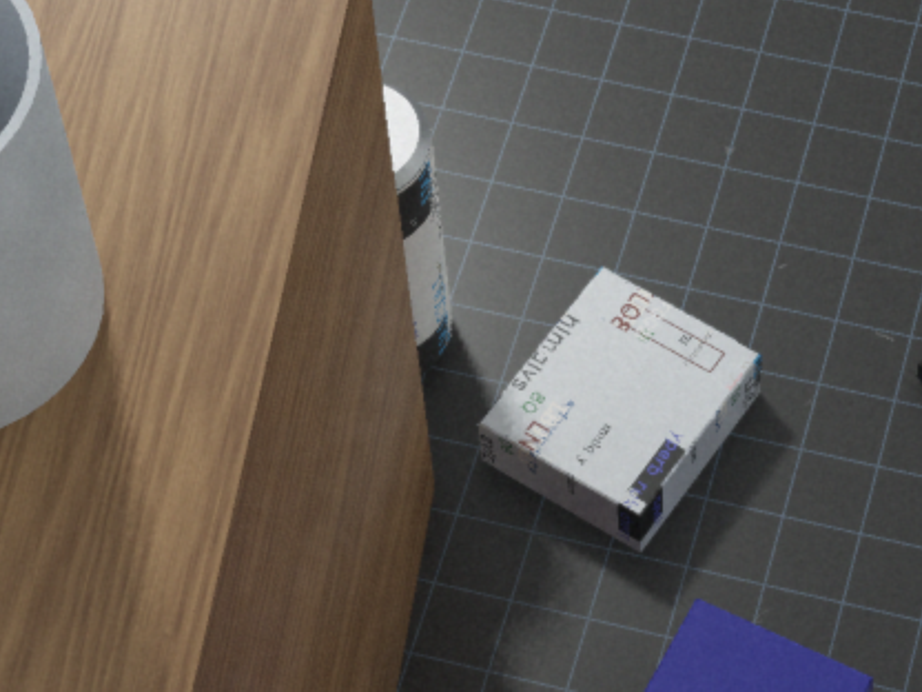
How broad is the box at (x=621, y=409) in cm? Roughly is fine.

8 centimeters wide.

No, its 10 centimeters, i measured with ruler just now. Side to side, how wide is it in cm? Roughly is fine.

10 centimeters wide.

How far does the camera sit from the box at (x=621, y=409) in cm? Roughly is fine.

164 centimeters.

